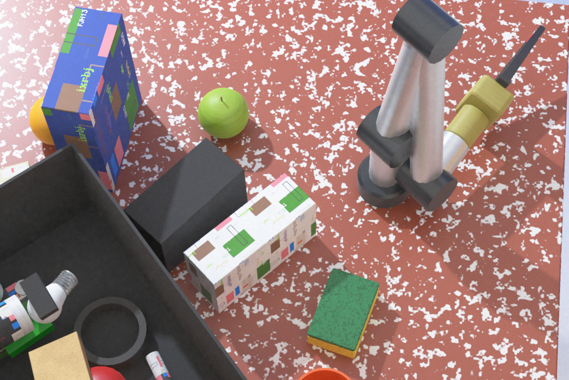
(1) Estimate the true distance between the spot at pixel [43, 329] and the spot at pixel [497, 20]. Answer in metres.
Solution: 0.81 meters.
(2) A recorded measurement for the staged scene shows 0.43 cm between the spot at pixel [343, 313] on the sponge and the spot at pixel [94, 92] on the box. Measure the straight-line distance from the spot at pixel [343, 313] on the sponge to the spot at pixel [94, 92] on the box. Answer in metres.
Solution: Roughly 0.43 meters. The 0.43 cm figure must have the wrong number or unit.
